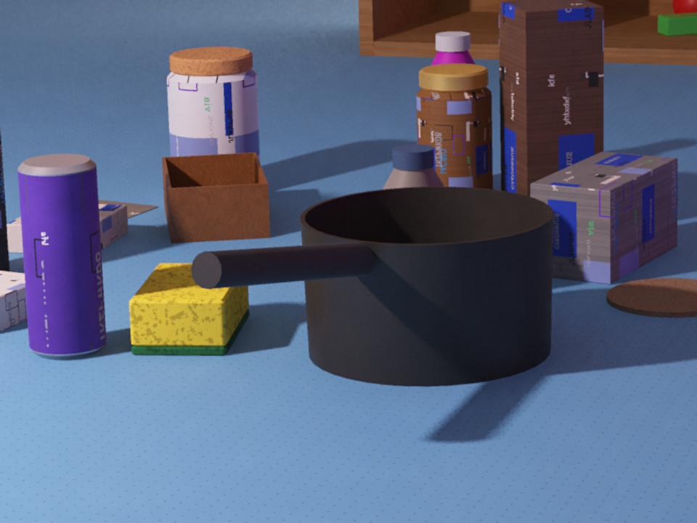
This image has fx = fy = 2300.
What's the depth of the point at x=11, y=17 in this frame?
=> I'd say 3.17 m.
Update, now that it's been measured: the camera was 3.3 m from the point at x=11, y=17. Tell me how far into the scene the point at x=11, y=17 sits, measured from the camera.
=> The answer is 3.3 m.
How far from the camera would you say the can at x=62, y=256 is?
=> The depth is 1.61 m.
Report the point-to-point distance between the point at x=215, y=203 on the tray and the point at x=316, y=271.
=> I get 0.49 m.
